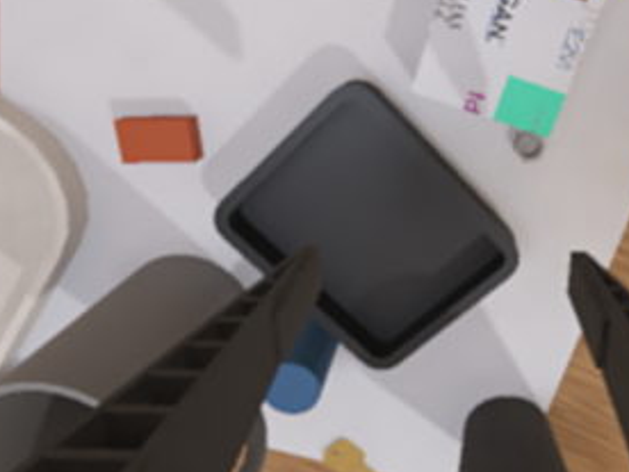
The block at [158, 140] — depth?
The range from the camera to the block at [158, 140] is 25.8 cm.
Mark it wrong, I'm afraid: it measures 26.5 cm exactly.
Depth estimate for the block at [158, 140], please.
Seen from the camera, the block at [158, 140] lies at a depth of 26.5 cm.
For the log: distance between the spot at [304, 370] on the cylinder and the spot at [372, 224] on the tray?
Between the spot at [304, 370] on the cylinder and the spot at [372, 224] on the tray, the distance is 7.4 cm.
